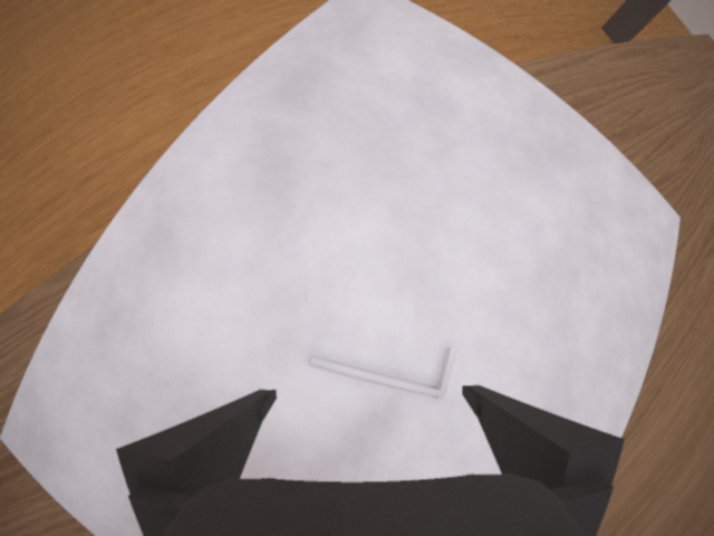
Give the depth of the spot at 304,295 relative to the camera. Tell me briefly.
The spot at 304,295 sits about 22 cm away.

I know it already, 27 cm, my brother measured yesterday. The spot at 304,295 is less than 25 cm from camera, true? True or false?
False.

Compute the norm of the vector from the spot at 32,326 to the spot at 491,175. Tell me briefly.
I get 45 cm.

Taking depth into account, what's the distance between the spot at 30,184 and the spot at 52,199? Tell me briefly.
Straight line: 20 cm.

